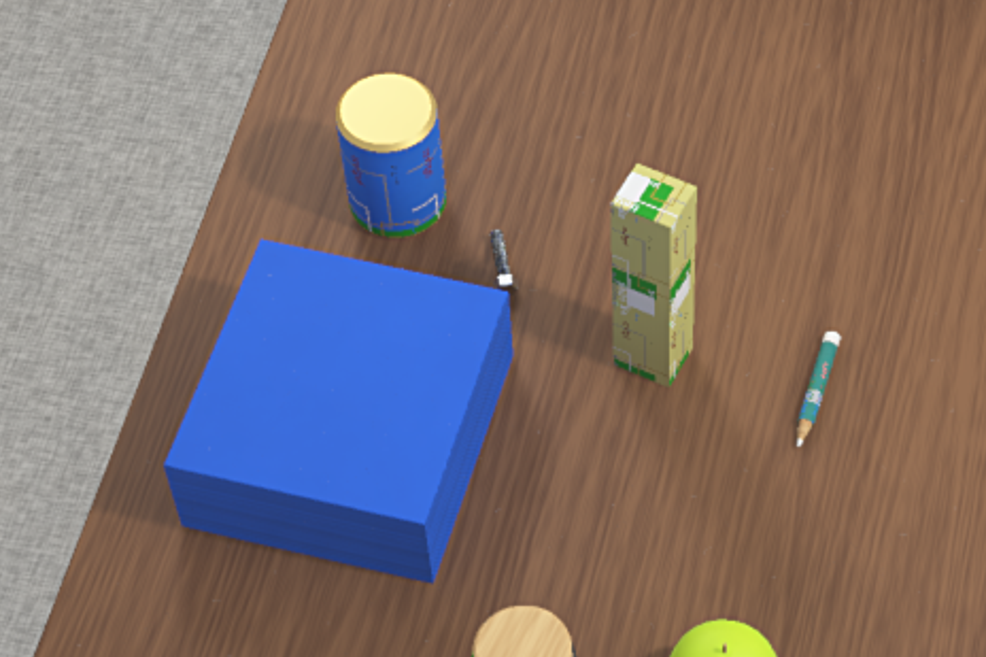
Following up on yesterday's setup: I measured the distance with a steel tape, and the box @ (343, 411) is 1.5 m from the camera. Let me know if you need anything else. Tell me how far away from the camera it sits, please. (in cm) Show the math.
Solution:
Distance from the camera = 150.0 cm (as stated)
Answer: 150.0 cm
